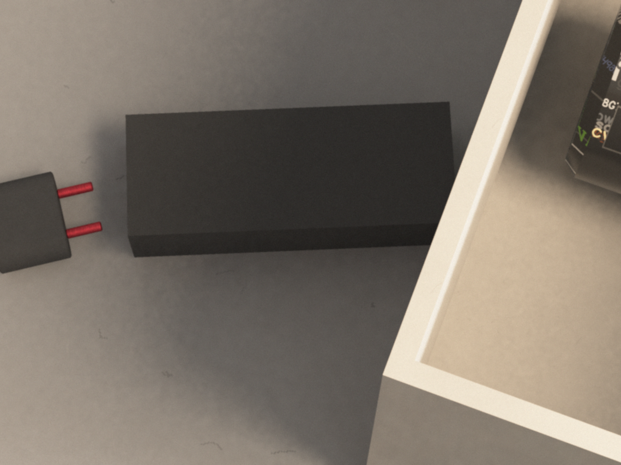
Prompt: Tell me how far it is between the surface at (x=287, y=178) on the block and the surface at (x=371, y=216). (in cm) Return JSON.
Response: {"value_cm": 4}

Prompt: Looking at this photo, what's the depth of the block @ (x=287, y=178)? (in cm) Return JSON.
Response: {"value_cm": 81.8}

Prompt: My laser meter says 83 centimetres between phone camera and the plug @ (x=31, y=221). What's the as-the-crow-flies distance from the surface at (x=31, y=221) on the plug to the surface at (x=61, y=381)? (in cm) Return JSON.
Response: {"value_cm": 7.1}

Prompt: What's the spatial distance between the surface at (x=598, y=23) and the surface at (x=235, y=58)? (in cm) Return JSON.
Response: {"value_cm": 16.8}

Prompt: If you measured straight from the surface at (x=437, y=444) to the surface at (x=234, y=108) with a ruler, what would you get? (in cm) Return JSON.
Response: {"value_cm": 24.5}

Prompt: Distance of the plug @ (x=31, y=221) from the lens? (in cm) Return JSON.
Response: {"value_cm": 83}

